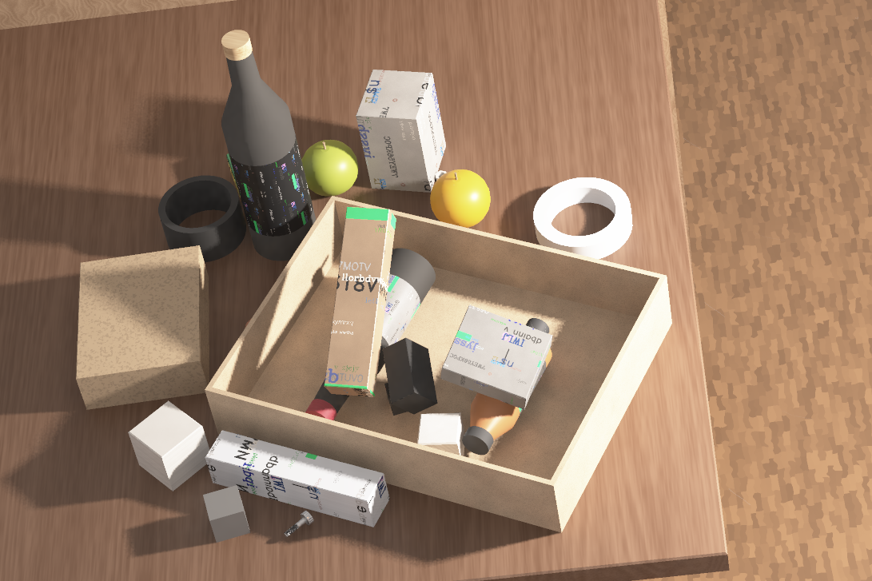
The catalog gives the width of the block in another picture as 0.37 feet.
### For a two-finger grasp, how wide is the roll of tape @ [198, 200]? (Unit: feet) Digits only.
0.3

